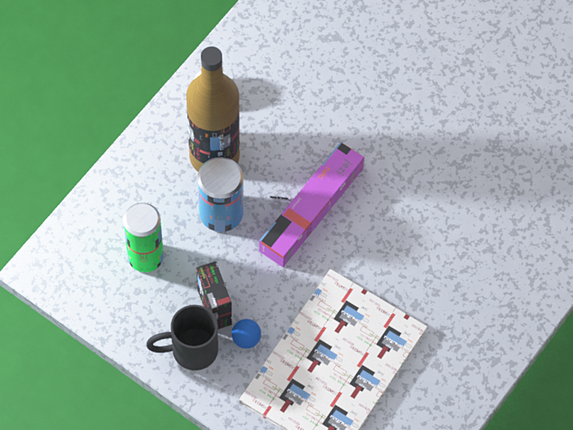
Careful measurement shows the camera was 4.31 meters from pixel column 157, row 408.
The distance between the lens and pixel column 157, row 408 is 4.31 meters.
